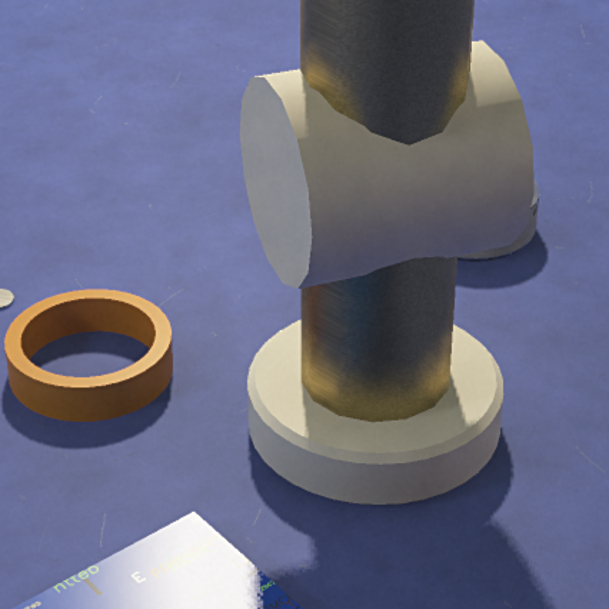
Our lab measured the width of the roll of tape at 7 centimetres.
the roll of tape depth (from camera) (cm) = 70
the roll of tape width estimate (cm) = 7
